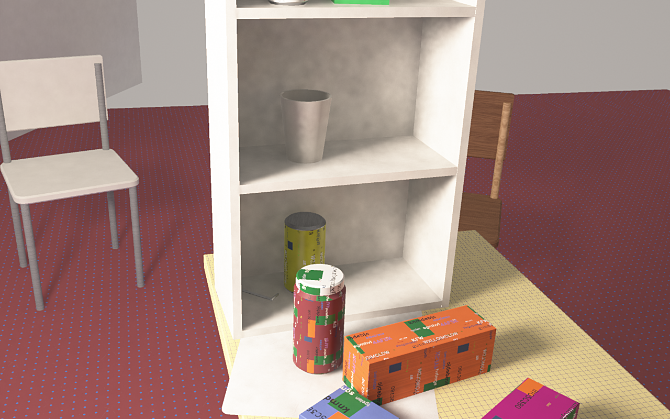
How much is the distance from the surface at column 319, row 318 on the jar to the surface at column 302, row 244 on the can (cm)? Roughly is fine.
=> 20 centimetres
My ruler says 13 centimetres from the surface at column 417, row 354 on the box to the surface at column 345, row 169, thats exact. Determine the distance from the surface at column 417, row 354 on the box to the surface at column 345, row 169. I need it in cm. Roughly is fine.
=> 13 centimetres
